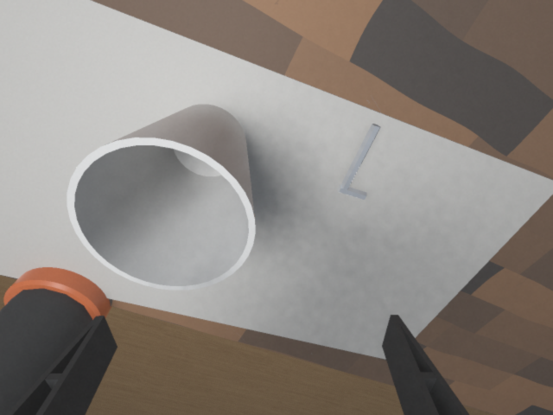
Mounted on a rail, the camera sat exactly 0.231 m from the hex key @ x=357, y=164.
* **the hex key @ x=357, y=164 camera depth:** 0.231 m.
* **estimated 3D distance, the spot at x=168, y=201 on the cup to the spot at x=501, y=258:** 0.307 m.
